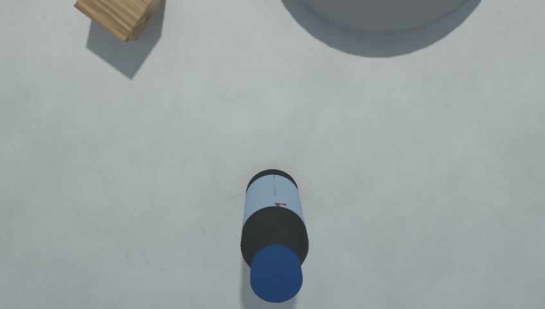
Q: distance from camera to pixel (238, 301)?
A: 42.2cm
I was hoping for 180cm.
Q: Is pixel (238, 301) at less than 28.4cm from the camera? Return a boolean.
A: False
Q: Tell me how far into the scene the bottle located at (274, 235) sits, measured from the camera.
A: 28.2cm
